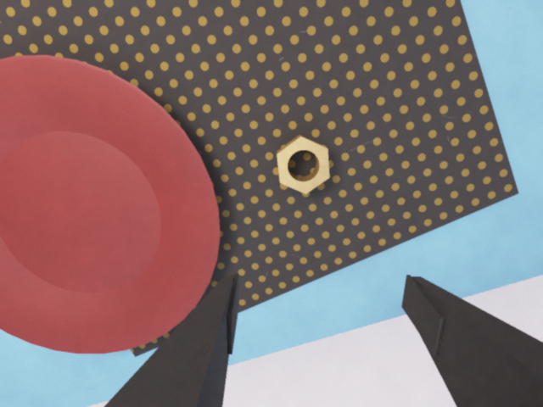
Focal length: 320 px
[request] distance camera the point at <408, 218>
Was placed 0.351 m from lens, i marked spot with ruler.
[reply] Depth: 0.351 m.
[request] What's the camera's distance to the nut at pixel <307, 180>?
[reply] 0.32 m.
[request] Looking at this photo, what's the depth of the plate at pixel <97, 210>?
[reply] The depth is 0.35 m.
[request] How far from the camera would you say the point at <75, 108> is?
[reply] 0.314 m from the camera.
